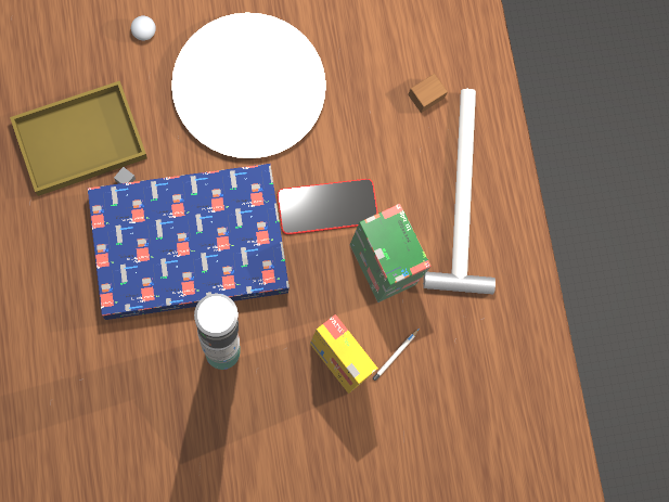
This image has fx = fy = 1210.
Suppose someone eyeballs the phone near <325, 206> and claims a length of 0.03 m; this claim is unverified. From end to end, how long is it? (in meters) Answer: Roughly 0.15 m.
